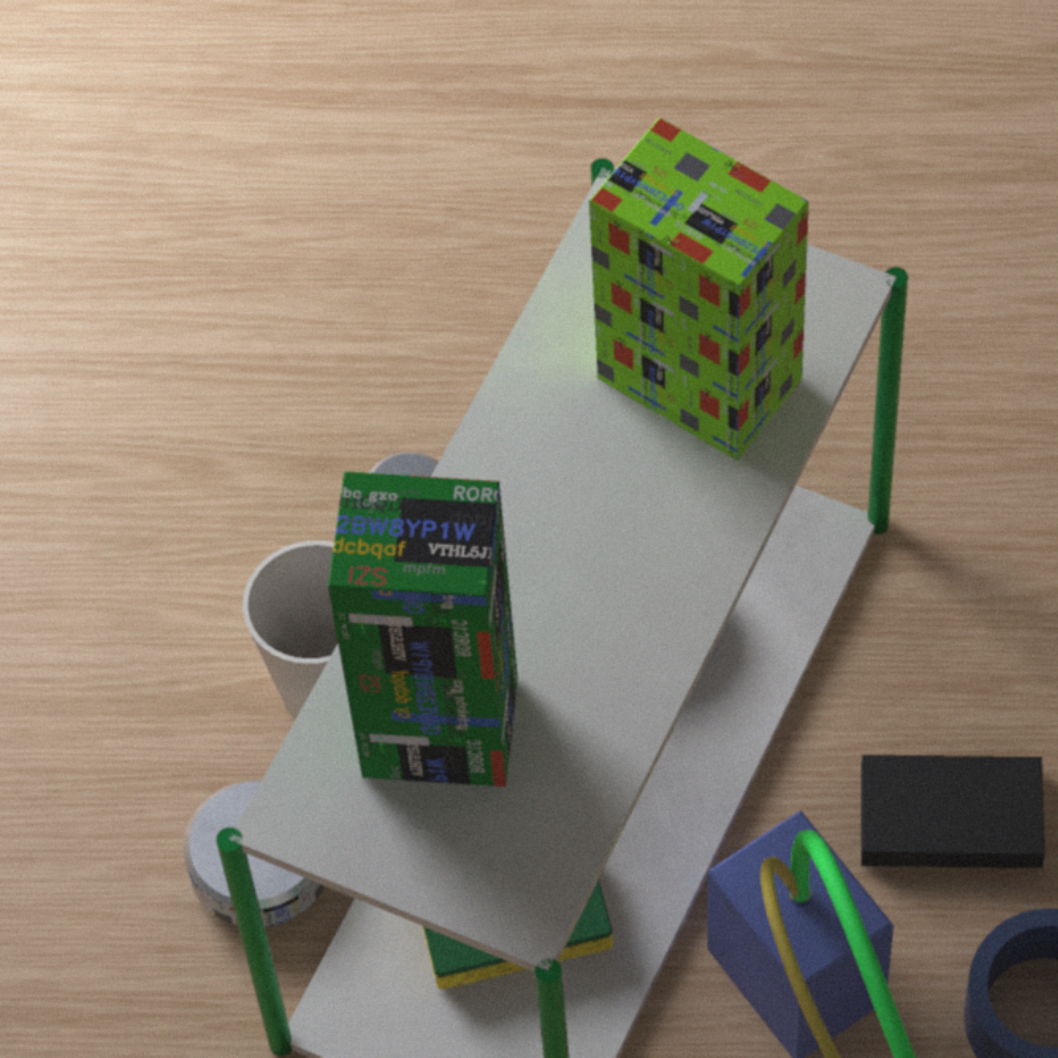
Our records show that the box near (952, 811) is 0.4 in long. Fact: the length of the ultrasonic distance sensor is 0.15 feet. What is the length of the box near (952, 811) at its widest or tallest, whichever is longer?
About 0.4 feet, going by the photo. Is 0.4 in a typo?

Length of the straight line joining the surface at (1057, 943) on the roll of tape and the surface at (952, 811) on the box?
0.3 feet

